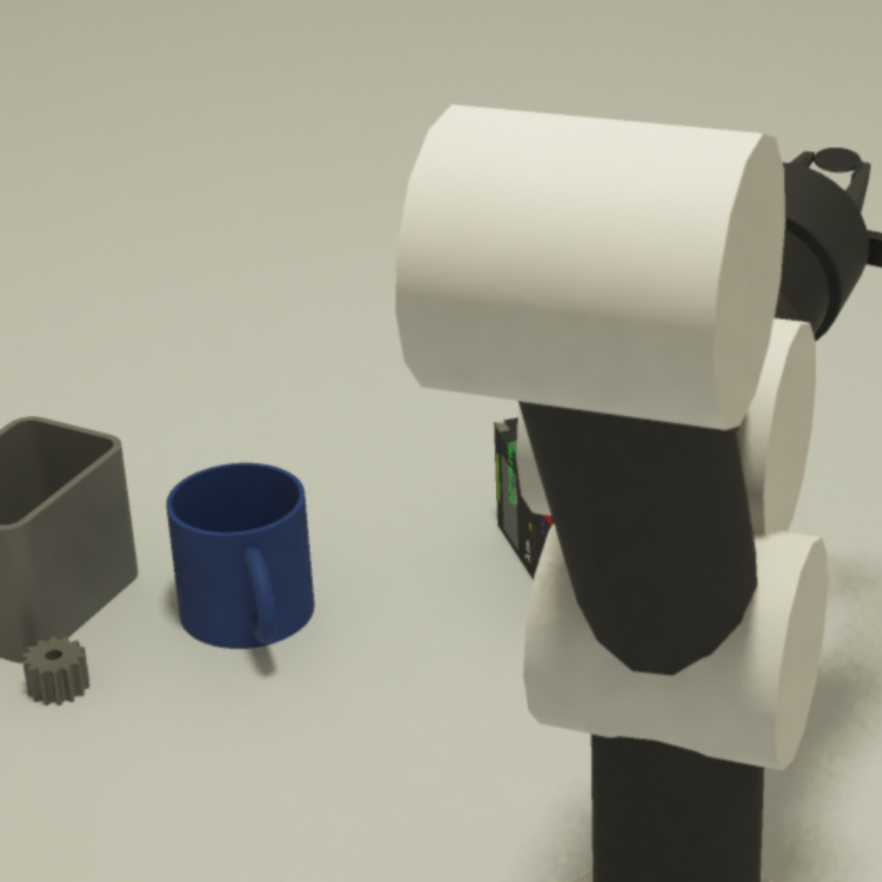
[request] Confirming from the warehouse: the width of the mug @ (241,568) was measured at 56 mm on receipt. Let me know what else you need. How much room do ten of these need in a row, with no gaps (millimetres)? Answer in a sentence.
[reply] That comes to 560 mm.
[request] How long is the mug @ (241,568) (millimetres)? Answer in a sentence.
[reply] Along its longest axis, the mug @ (241,568) measures 80 mm.
